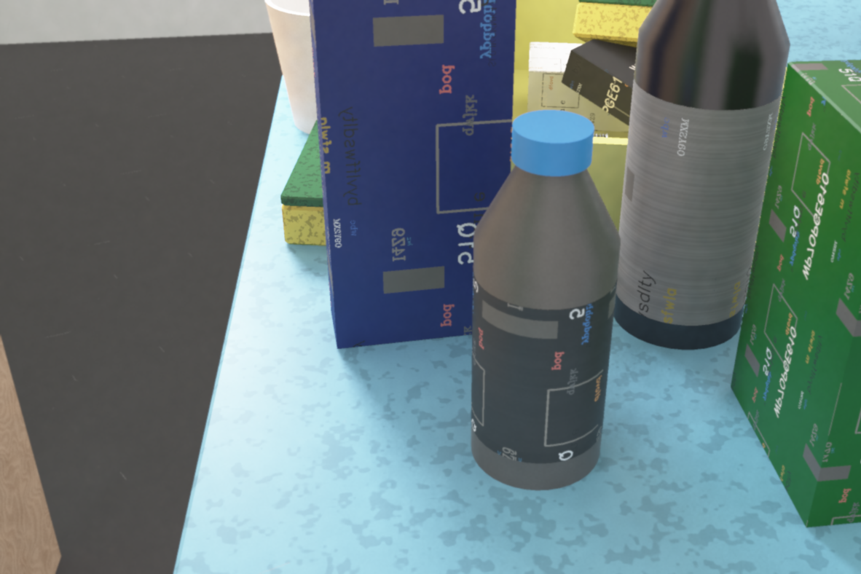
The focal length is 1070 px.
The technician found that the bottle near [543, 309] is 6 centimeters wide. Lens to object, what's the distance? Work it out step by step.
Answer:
Physical size: about 6.0 cm (as stated)
Endpoints: (473, 298), (614, 301)
Apparent size = sqrt((614 - 473)^2 + (301 - 298)^2) = 141 px
Depth = focal length * physical size / apparent size = 1070 * 6.0 / 141 = 45.5 cm
